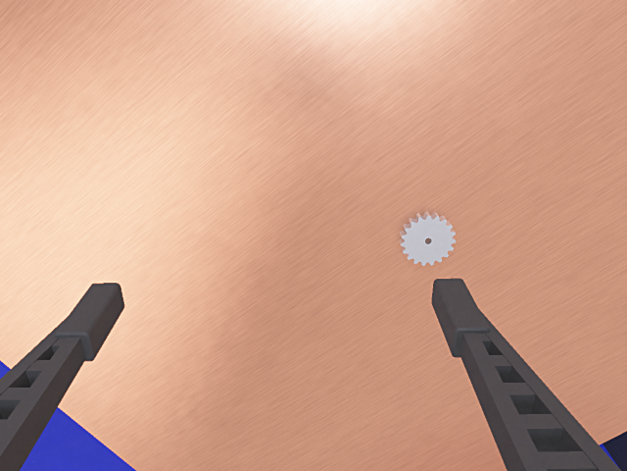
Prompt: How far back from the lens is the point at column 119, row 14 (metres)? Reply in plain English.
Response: Somewhere near 0.362 m.

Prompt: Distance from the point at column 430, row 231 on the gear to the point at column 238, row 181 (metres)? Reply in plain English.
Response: Close to 0.164 m.

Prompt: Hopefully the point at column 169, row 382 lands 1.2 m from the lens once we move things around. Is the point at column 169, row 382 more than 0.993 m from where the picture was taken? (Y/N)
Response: N

